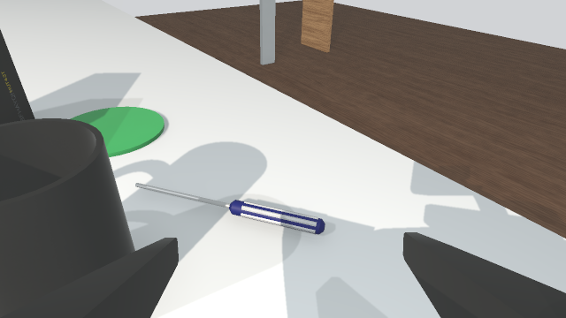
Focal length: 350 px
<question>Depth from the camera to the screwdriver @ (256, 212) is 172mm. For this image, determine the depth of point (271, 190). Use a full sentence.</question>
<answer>In camera coordinates, point (271, 190) has a depth of 198mm.</answer>
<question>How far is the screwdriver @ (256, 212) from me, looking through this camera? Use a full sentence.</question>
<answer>The z-distance from the camera to the screwdriver @ (256, 212) is 172mm.</answer>
